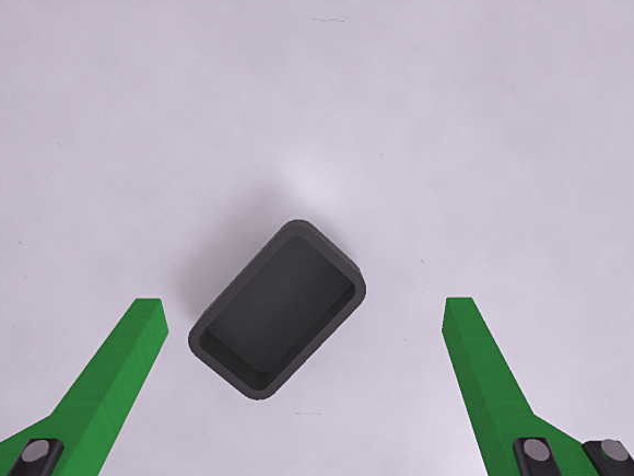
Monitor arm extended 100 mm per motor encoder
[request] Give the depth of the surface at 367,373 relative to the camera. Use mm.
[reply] 296 mm.
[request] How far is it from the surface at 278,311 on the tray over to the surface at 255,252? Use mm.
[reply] 42 mm.
